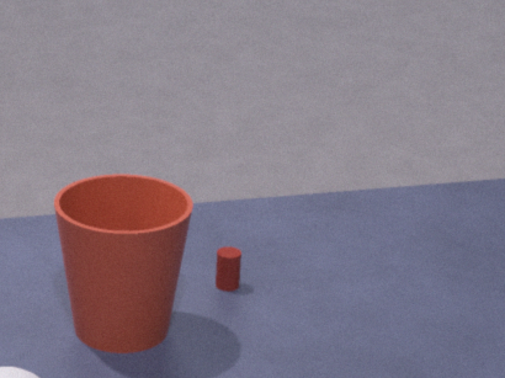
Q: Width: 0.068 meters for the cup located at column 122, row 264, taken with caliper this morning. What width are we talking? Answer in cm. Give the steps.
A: Physical size ~ 6.8 cm (your figure)
So the width is 6.8 cm.
